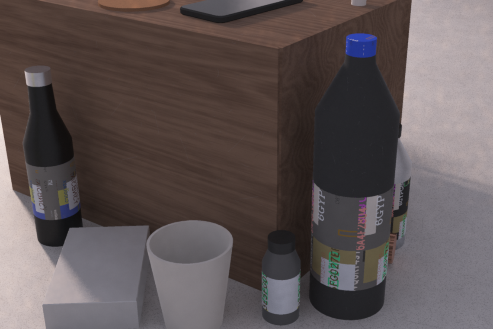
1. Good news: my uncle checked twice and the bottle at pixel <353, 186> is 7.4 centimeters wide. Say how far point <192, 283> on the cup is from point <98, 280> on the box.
about 12 centimeters
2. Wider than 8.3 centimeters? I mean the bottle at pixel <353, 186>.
nope
